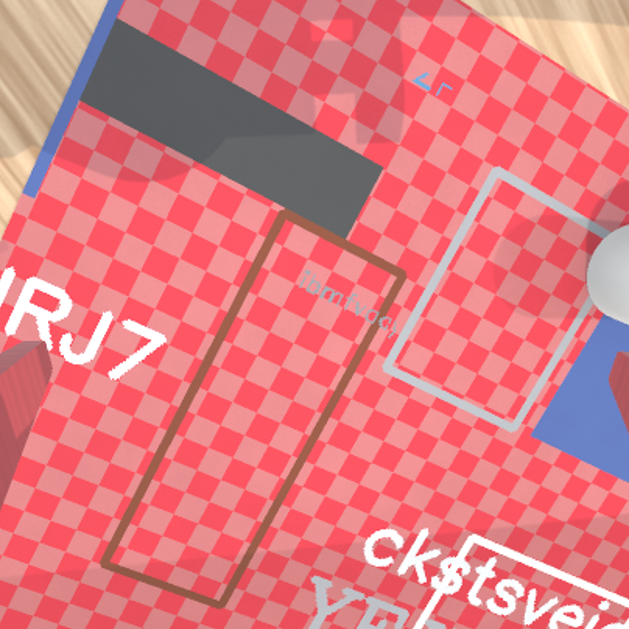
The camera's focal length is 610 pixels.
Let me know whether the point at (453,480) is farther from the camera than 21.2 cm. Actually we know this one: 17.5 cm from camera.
No
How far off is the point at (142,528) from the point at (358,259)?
9.3 cm
